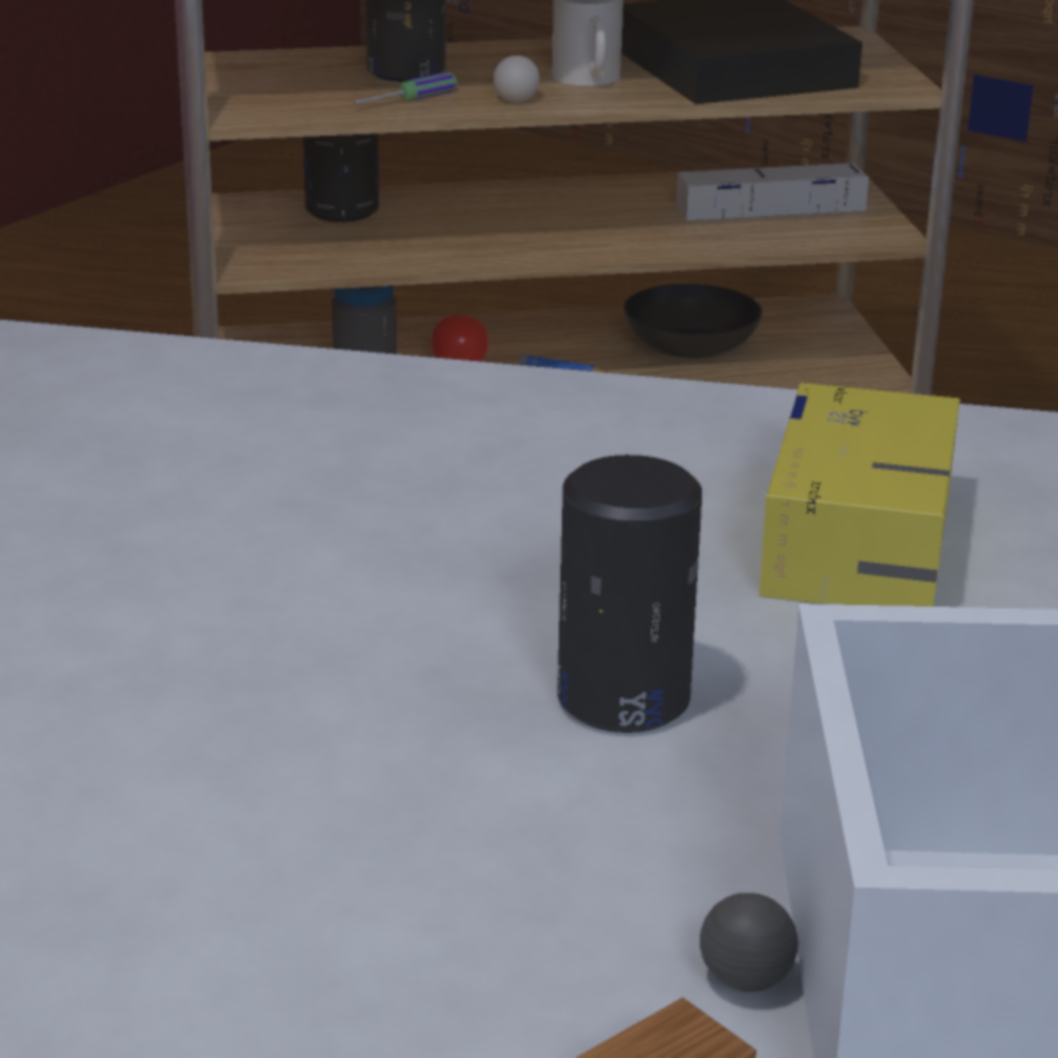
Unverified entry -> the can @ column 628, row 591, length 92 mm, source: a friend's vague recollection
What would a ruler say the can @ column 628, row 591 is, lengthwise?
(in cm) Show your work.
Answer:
Distance: about 107.3 cm
Opposite edges: (625, 732), (633, 455)
Size in the image = sqrt((633 - 625)^2 + (732 - 455)^2) = 277 px
Focal length: about 2240 px
Actual size = distance * size in the image / focal length = 107.3 * 277 / 2240 = 13.3 cm
